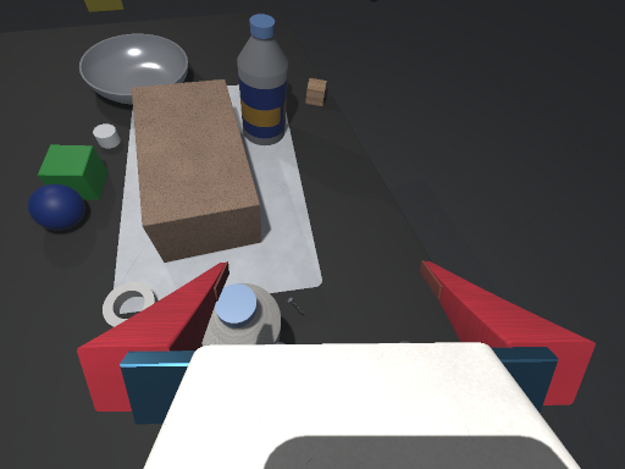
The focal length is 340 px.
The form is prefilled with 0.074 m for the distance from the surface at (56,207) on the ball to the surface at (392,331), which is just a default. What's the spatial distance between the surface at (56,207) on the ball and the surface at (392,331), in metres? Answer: 0.414 m
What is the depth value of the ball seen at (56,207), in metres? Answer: 0.388 m
